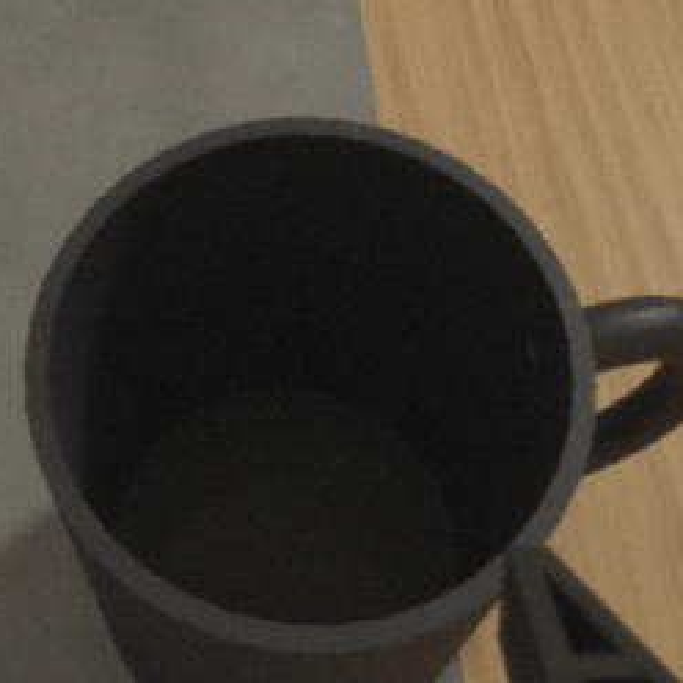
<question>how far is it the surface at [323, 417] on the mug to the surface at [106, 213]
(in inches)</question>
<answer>around 4.1 in</answer>
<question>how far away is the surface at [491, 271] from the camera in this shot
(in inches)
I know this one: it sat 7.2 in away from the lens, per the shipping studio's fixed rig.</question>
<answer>7.2 in</answer>
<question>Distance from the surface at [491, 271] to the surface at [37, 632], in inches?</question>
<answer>around 4.7 in</answer>
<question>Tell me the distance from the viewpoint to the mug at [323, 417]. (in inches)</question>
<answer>around 10.2 in</answer>
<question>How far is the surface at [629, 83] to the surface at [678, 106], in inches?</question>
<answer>around 0.5 in</answer>
